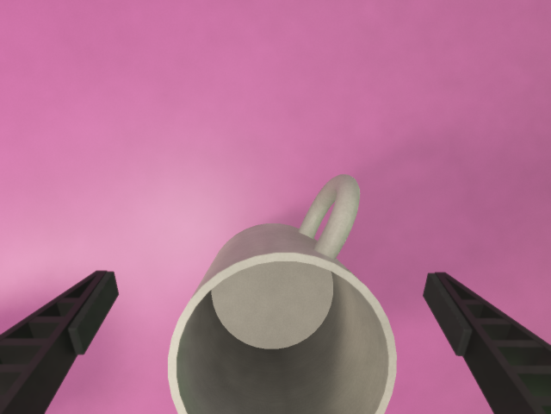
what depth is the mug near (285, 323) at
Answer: 0.237 m or so.
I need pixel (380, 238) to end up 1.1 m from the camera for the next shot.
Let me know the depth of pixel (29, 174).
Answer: Estimated at 0.228 m.
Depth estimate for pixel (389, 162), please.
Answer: 0.238 m.
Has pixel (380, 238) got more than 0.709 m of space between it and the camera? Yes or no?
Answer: No.
